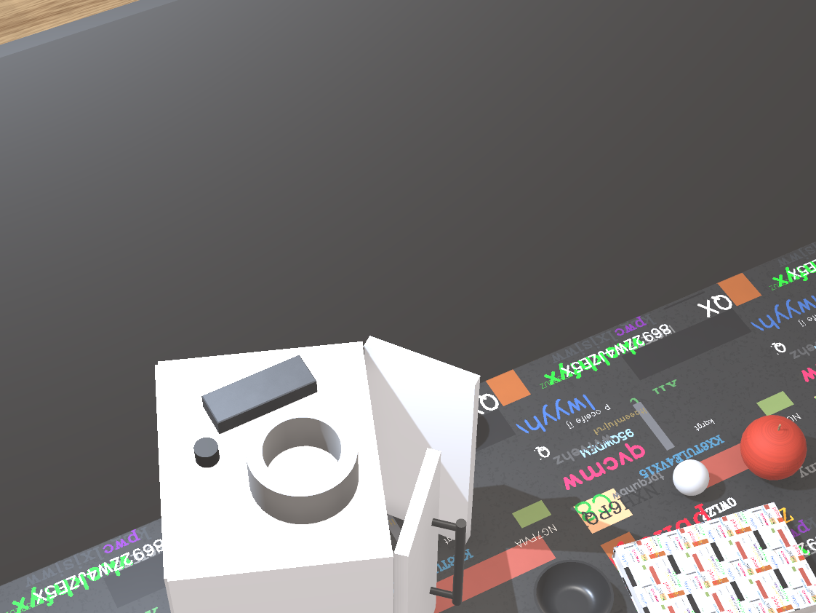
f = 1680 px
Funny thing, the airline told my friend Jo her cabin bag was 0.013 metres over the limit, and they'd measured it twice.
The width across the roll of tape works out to 0.1 metres.
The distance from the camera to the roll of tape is 1.7 metres.
